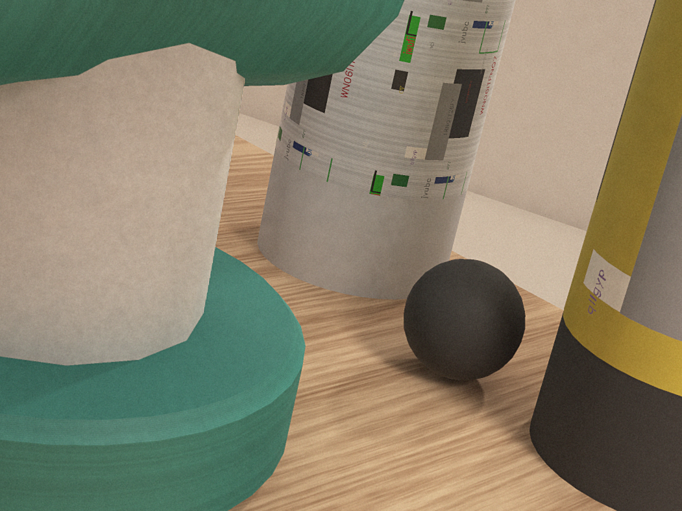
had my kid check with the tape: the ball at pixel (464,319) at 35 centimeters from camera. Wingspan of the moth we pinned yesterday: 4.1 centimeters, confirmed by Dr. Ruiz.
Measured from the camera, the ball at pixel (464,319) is 35 centimeters away.
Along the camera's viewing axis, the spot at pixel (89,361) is 27 centimeters out.
